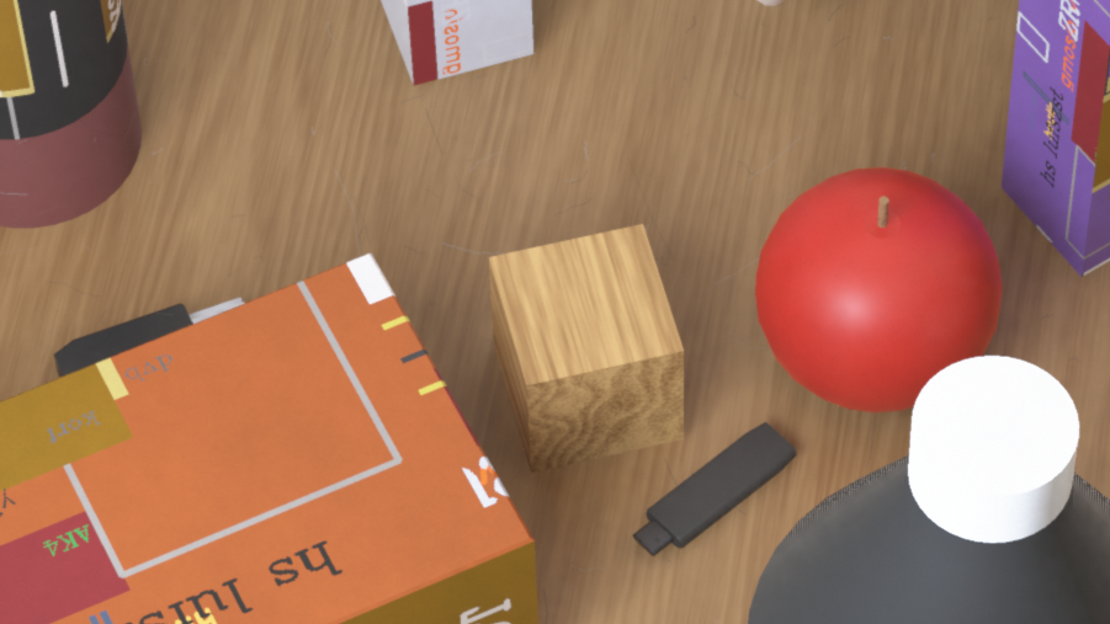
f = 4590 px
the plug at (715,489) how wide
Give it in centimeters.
Approx. 1.4 cm
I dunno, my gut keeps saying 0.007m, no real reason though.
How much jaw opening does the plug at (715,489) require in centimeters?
Approx. 1.4 cm
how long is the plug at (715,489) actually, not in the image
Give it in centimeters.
Approx. 4.8 cm
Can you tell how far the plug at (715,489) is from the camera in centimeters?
Approx. 117.9 cm
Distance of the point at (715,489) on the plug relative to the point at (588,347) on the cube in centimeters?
Approx. 5.2 cm
